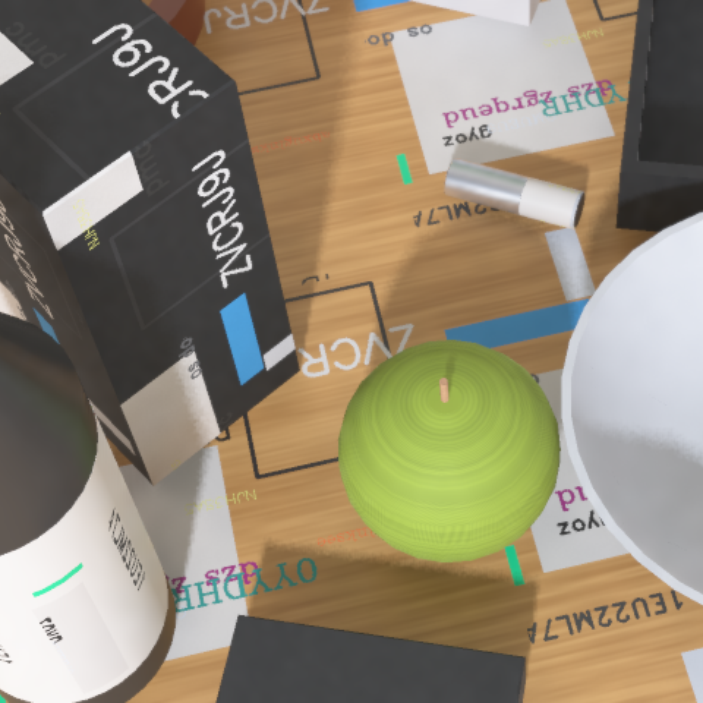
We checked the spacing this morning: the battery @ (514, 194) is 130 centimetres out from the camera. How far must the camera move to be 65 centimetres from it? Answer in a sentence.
That would be 65 centimetres.
